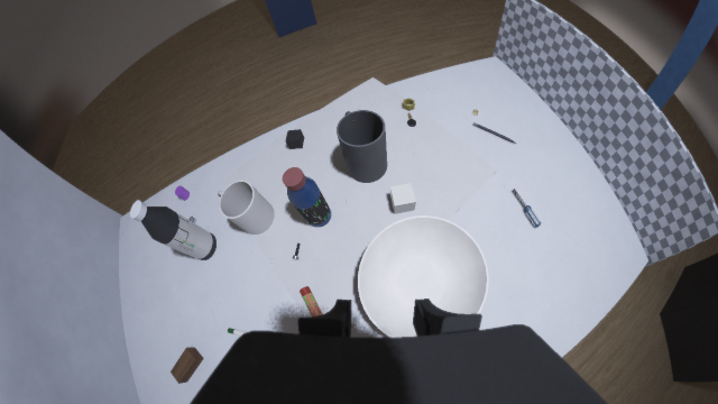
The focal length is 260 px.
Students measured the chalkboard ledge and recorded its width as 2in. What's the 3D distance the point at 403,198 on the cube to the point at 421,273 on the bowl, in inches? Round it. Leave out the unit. 5
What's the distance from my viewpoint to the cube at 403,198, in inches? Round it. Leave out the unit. 16
